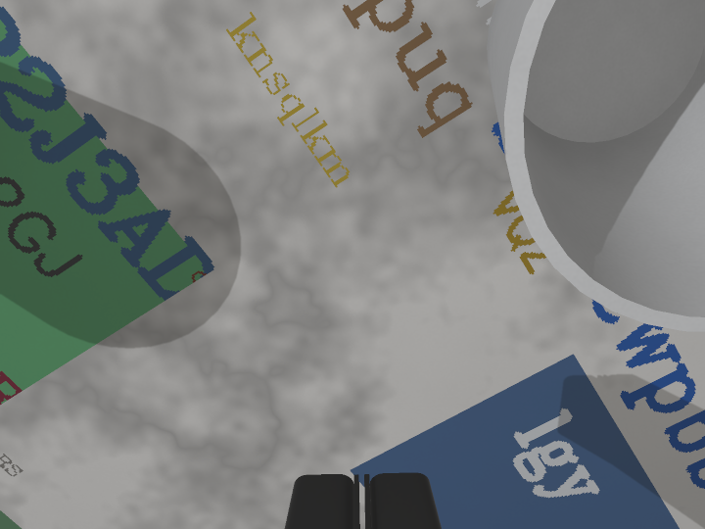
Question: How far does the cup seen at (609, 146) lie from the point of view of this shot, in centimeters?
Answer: 18

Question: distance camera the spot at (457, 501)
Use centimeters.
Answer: 24.1

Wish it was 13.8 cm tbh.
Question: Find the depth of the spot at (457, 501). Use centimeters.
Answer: 24.1

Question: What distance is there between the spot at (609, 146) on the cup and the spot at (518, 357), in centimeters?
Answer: 7.3

